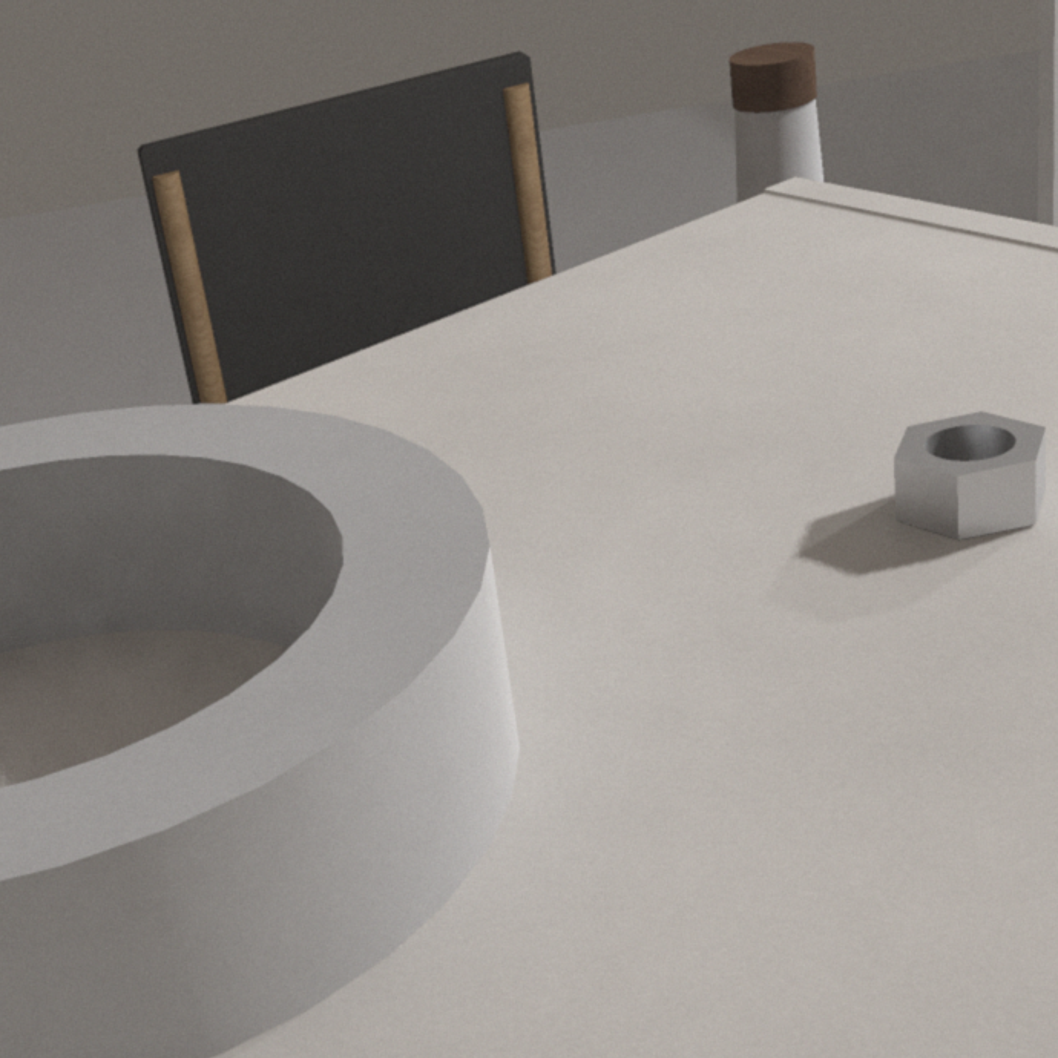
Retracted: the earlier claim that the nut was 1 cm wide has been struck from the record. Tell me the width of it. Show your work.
Depth ≈ 23.4 cm
Edge pixels: (894, 476), (1044, 476)
Size in the image = 1044 - 894 = 150 px
Focal length ≈ 2000 px
Actual size = depth × size in the image / focal length = 23.4 × 150 / 2000 = 1.8 cm
